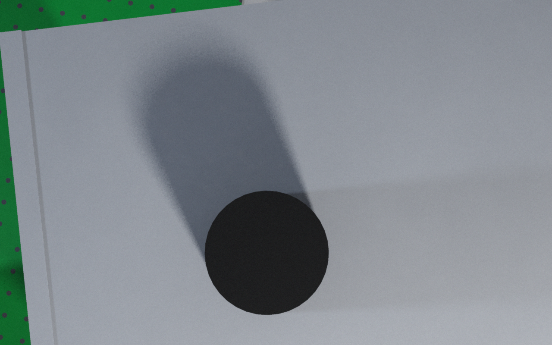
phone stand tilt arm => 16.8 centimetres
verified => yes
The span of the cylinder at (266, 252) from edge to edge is 4.6 centimetres.
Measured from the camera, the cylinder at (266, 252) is 47.4 centimetres away.
